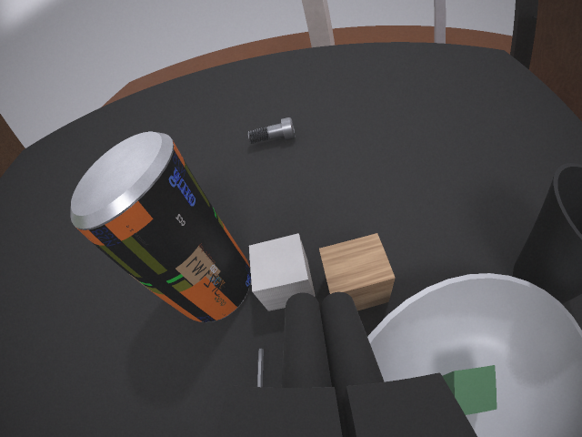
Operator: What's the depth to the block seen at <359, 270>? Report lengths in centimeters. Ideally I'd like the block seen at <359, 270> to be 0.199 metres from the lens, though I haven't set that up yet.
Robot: 14.7 centimetres
